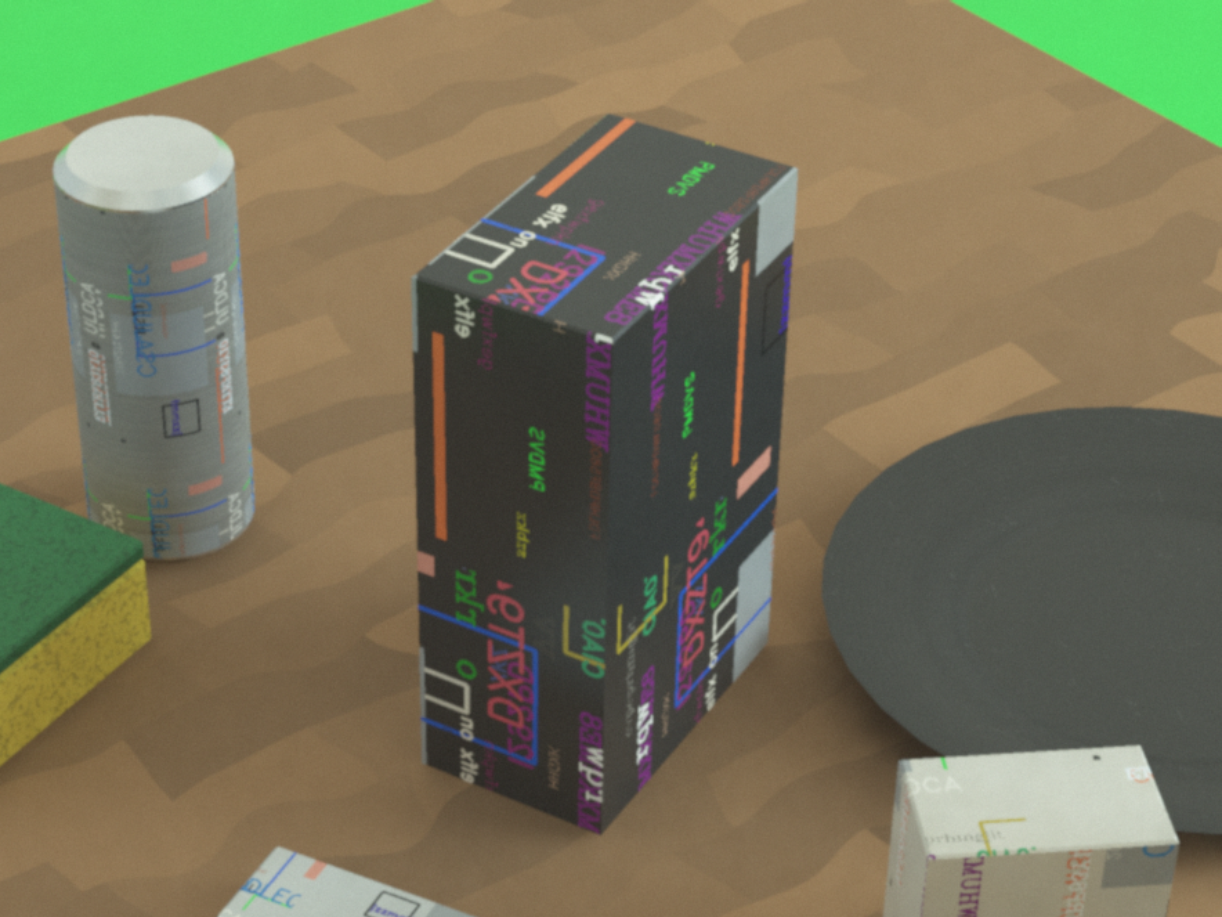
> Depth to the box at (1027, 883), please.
774 mm from the camera.
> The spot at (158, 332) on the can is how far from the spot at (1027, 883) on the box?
307 mm
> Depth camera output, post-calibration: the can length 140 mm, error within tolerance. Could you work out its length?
It's 140 mm.
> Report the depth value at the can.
The depth is 908 mm.
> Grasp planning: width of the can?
52 mm wide.
